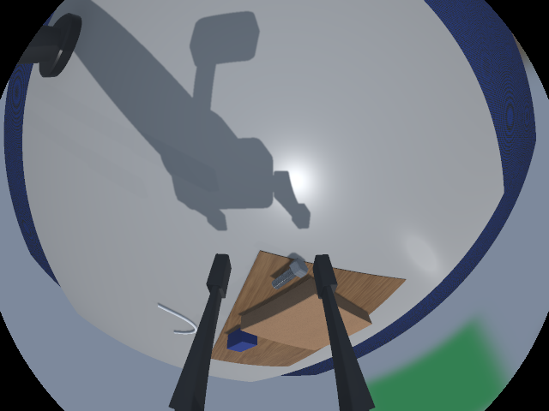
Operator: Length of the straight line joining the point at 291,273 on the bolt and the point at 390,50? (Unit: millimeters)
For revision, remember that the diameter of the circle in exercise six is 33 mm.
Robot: 246
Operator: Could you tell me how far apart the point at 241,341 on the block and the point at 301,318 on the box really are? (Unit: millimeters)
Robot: 118
